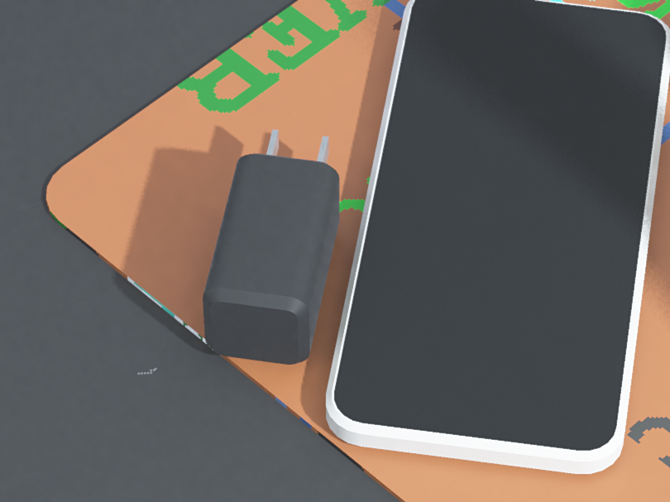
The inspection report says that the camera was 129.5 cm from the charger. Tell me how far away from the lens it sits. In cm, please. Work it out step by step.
Distance = 129.5 cm (given)
There's nothing to calculate: the depth is 129.5 cm.
